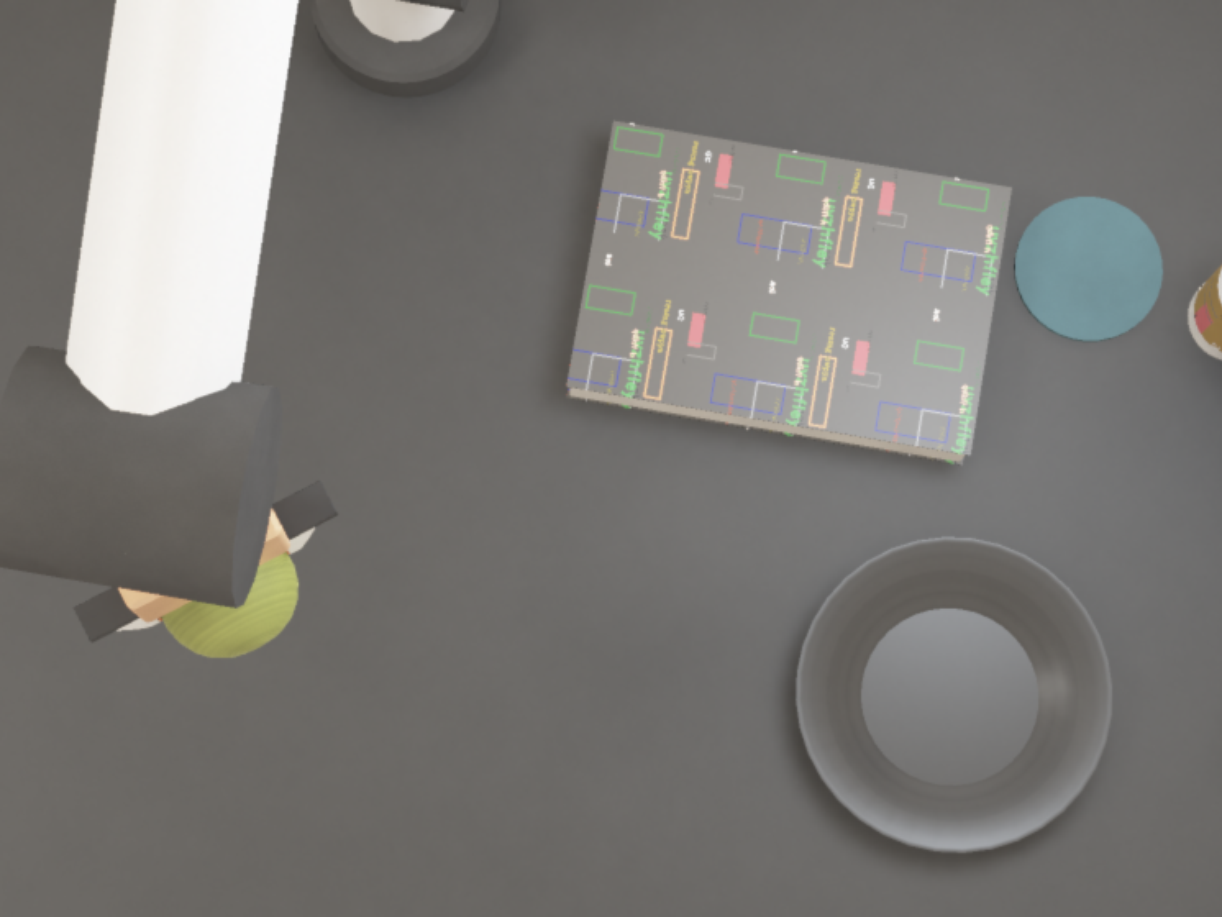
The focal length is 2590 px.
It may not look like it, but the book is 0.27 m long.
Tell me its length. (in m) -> 0.27 m, going by the figure you gave.
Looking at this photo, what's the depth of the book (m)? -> It's 1.72 m away.
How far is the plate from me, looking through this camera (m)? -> The depth is 1.72 m.
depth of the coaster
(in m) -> That's 1.76 m.
